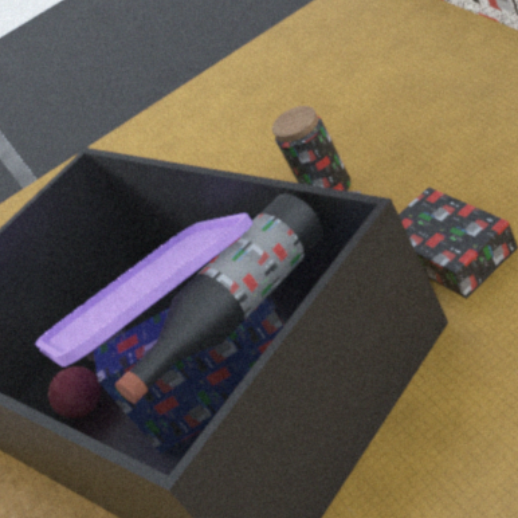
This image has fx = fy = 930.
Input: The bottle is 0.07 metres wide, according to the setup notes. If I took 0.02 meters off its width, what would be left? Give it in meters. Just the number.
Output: 0.05
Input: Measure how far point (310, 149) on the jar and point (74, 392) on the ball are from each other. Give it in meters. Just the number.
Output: 0.462
